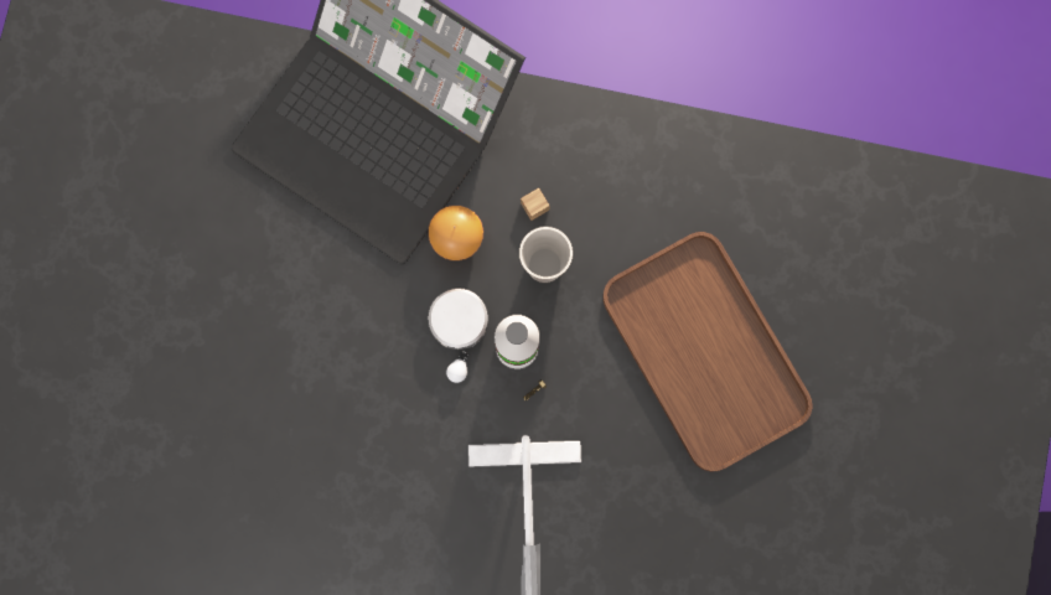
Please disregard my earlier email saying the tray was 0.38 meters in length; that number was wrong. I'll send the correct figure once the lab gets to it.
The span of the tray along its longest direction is 0.32 meters.
